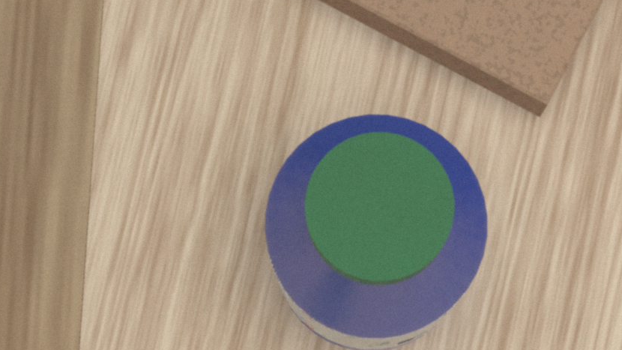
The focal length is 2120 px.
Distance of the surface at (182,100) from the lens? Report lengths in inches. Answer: 21.7in
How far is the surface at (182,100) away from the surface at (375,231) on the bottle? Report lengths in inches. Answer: 5.4in
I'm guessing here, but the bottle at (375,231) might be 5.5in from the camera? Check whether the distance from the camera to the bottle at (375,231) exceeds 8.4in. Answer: Yes
